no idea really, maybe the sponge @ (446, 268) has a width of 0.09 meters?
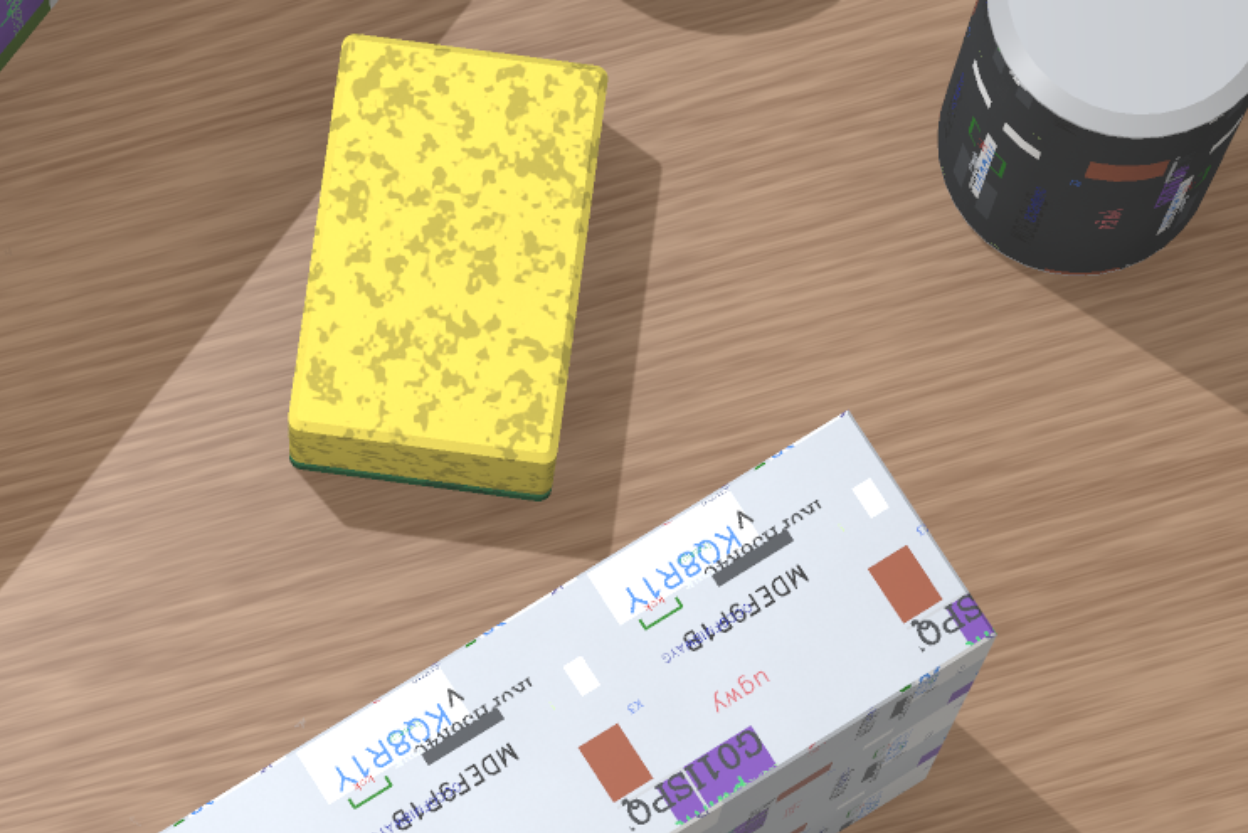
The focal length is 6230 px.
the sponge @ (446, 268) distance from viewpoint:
1.44 meters
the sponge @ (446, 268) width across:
0.06 meters
